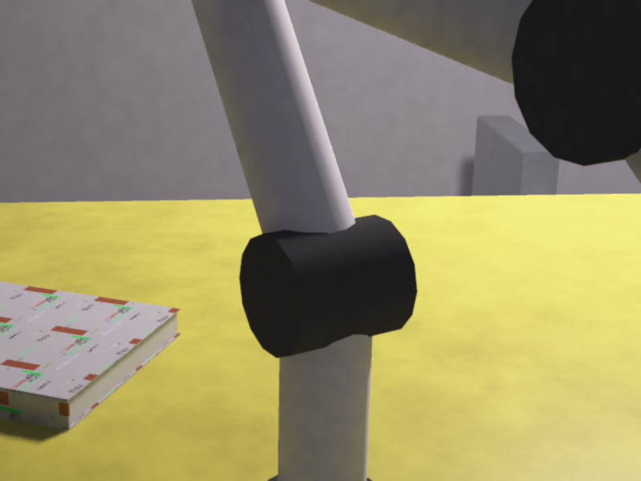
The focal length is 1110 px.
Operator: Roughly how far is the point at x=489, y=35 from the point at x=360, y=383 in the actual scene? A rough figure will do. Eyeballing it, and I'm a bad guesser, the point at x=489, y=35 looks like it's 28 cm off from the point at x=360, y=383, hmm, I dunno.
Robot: 20 cm
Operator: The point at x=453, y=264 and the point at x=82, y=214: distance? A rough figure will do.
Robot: 39 cm
